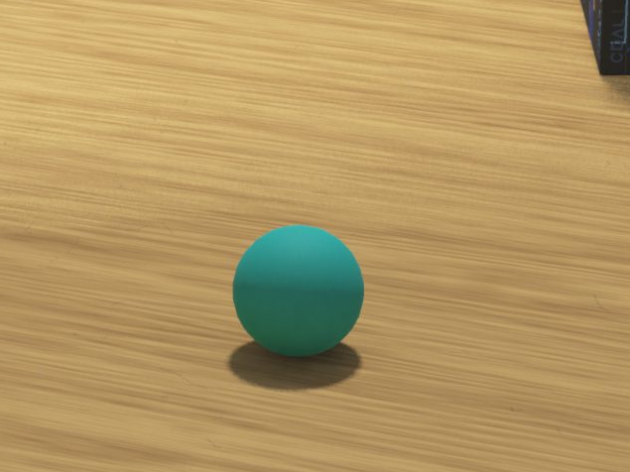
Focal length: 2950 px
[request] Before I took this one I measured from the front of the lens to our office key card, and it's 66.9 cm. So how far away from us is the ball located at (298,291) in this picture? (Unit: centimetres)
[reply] 71.6 cm.
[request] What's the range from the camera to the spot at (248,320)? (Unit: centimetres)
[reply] 72.4 cm.
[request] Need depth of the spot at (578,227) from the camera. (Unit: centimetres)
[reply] 82.1 cm.
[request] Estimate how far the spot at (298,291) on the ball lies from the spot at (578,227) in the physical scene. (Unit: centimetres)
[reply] 13.2 cm.
